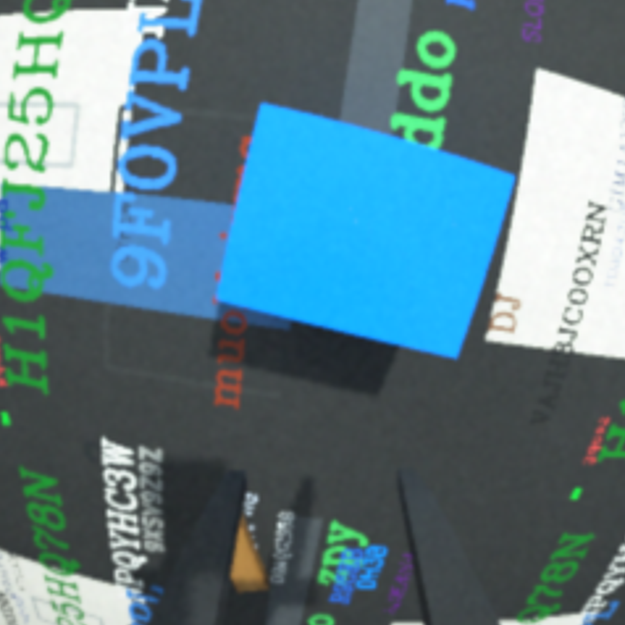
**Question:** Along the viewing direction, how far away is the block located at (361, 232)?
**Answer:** Roughly 5.8 inches.

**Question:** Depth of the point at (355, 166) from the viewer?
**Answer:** 5.6 inches or so.

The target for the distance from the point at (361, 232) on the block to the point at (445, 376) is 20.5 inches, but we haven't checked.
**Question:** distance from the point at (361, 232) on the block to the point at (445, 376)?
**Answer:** Close to 4.5 inches.

